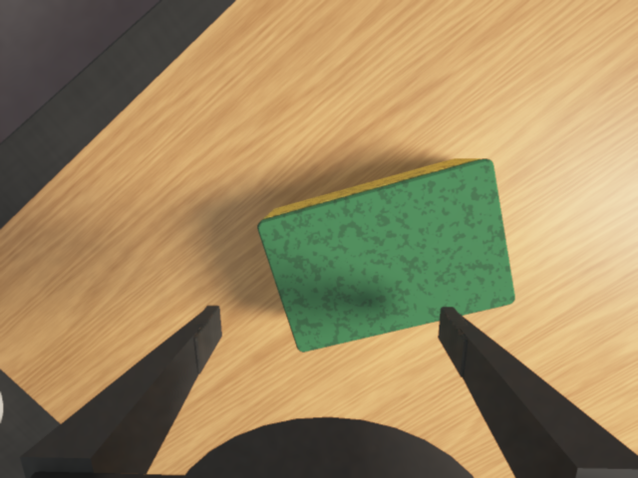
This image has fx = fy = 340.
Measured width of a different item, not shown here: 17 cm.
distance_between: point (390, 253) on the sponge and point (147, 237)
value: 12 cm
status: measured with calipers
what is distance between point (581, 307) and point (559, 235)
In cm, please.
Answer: ~4 cm.
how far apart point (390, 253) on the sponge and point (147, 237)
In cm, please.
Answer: 12 cm.
